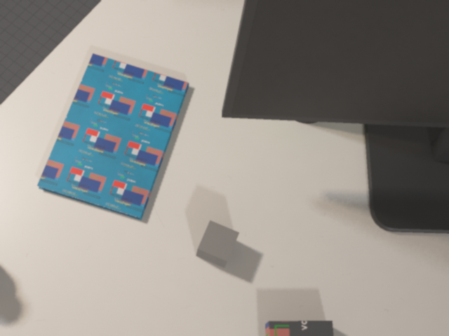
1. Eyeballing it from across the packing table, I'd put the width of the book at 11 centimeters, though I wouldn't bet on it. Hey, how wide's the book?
12.7 centimeters
